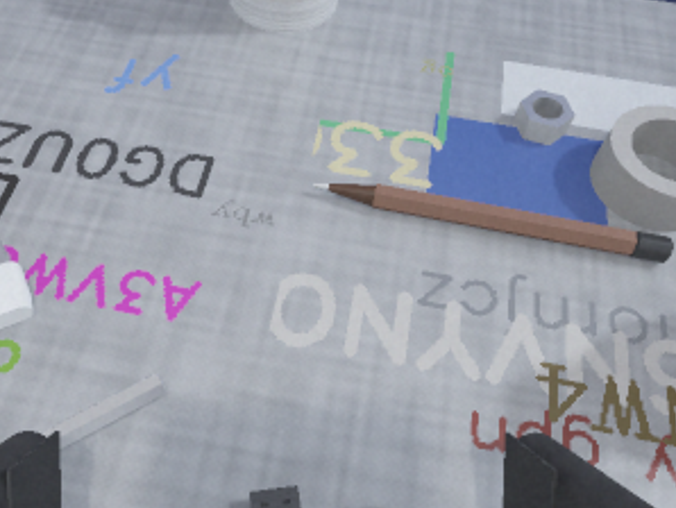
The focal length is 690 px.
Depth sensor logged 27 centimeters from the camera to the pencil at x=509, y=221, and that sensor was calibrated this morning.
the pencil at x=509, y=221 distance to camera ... 27 centimeters
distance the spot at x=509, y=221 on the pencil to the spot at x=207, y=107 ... 13.8 centimeters
